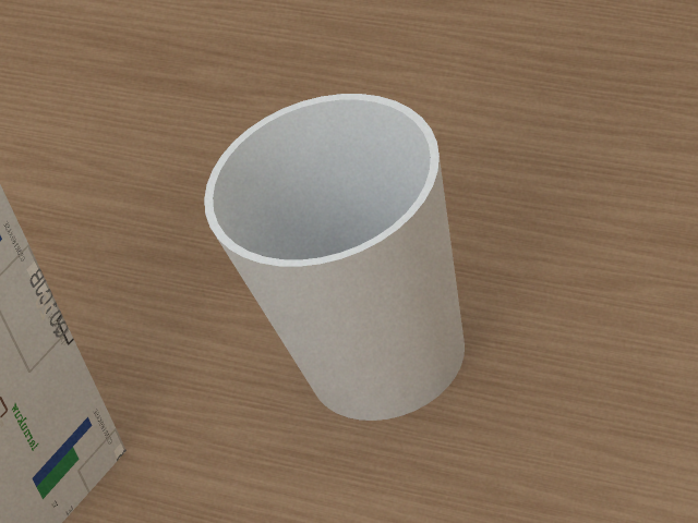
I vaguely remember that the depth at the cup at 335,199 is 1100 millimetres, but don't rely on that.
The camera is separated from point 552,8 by 1154 millimetres.
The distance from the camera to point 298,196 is 1025 millimetres.
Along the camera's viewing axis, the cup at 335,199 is 1030 millimetres out.
